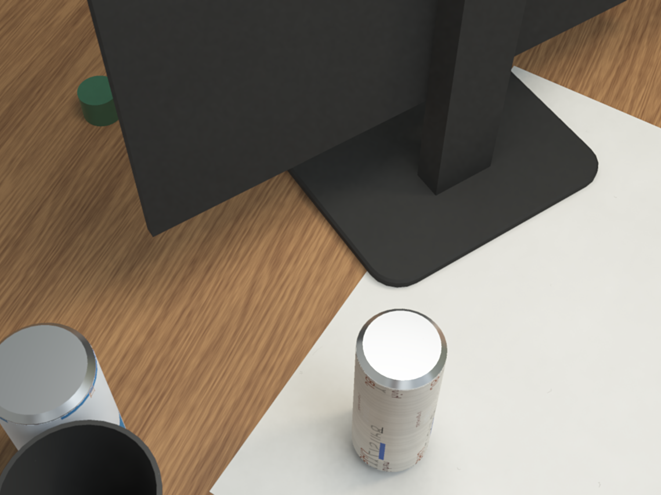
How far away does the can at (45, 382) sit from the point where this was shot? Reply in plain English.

About 22.3in.

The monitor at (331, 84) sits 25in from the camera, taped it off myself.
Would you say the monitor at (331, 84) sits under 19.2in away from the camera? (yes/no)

no

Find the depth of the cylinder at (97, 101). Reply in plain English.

31.6in from the camera.

